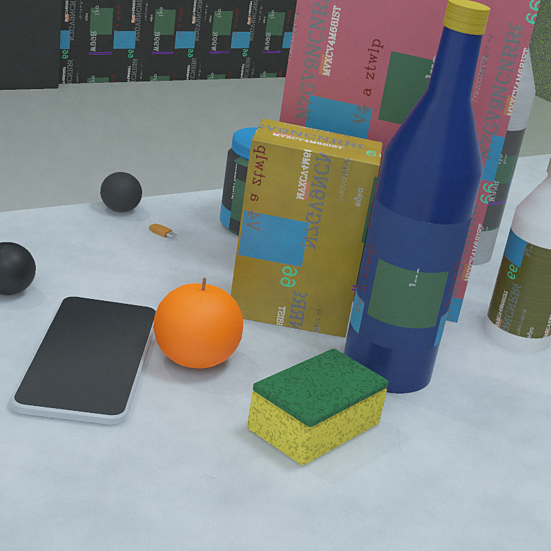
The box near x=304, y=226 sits 31.7 inches from the camera.
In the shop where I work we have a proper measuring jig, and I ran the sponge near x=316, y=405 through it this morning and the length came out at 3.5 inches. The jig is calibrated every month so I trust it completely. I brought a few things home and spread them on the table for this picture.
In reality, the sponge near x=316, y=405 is 2.4 inches wide.
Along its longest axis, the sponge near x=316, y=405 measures 3.5 inches.
